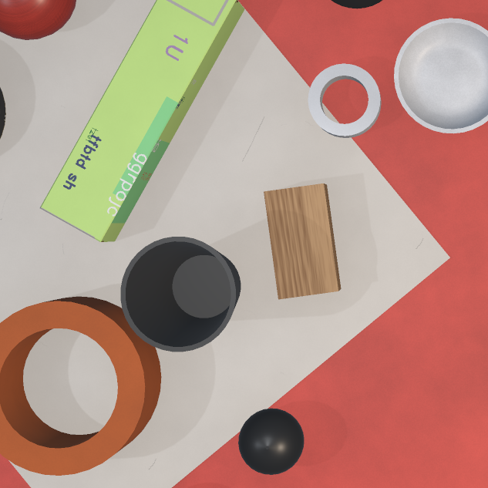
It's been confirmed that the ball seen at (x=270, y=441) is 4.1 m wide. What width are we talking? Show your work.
4.1 m can't be right, so I'll go by the picture.
Distance from the camera: about 76.6 cm
Opposite edges: (238, 441), (303, 441)
Apparent size = 303 - 238 = 65 px
Focal length: about 1190 px
True size = distance from the camera * apparent size / focal length = 76.6 * 65 / 1190 = 4.2 cm
